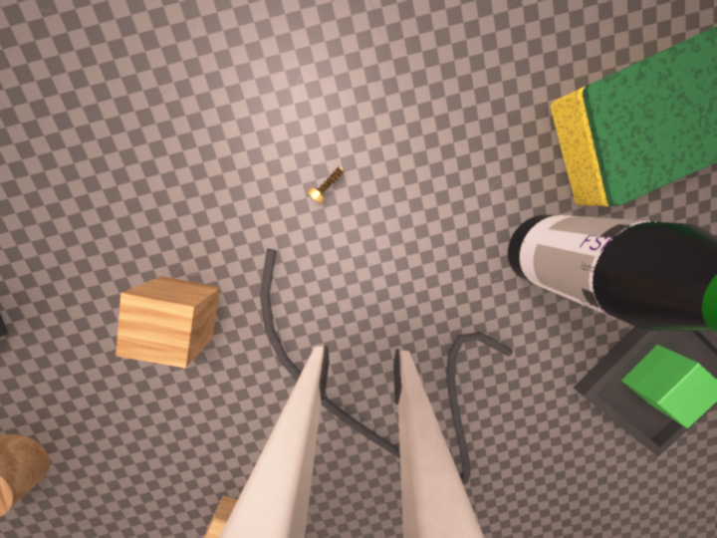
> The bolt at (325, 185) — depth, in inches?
7 inches
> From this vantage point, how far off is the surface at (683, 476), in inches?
11 inches
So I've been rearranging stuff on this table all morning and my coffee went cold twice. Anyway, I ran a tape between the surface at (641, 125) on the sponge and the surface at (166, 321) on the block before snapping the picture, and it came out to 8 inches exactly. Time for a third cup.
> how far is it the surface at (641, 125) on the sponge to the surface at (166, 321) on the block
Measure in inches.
8 inches
